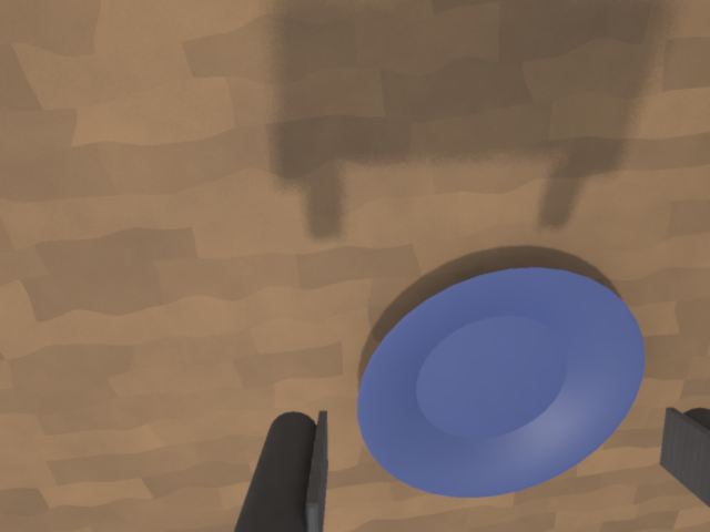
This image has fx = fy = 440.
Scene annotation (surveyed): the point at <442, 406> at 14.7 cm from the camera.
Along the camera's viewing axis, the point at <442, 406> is 14.7 cm out.
